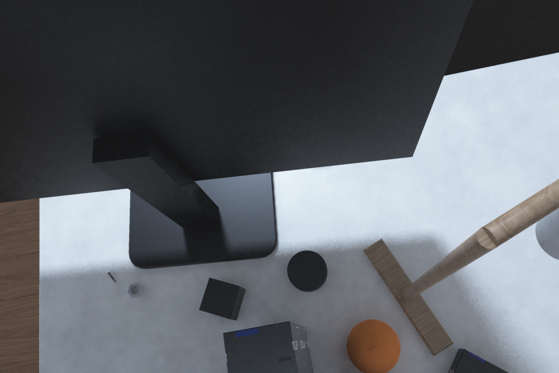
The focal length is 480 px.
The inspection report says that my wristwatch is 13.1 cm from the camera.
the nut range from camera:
68.7 cm.
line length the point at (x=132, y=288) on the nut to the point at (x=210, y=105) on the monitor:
38 cm.
